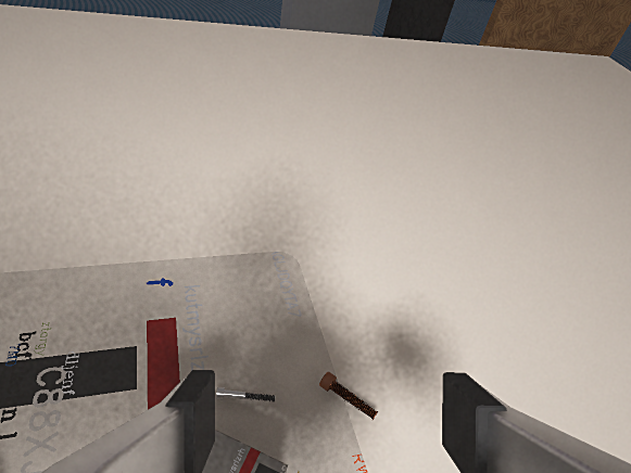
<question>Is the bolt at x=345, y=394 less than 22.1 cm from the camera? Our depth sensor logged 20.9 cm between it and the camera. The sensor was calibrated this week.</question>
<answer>yes</answer>
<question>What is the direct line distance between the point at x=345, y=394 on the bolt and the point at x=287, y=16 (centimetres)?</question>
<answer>~216.4 cm</answer>
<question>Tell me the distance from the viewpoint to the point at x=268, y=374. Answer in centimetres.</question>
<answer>~21.6 cm</answer>
